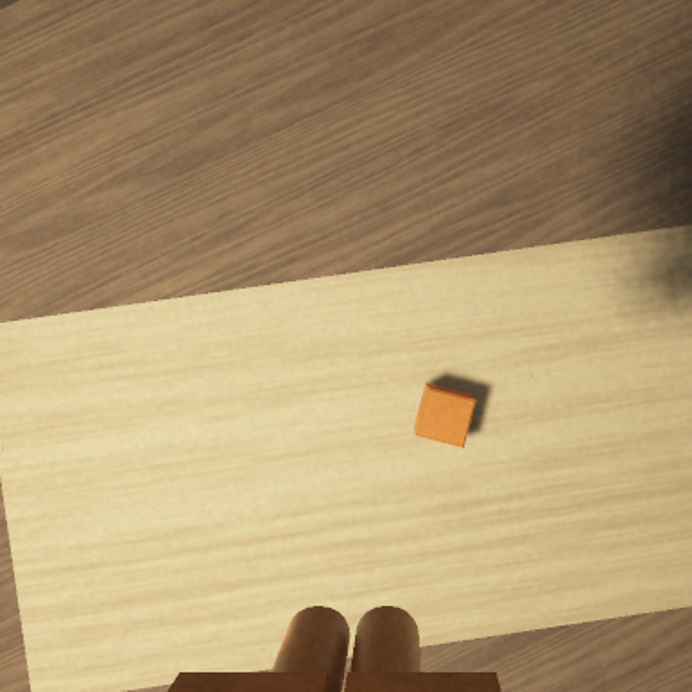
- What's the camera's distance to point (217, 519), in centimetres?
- Approximately 40.2 centimetres.
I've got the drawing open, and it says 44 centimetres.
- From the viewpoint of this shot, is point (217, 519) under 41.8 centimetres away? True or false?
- False
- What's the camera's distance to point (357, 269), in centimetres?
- Depth: 42.8 centimetres.
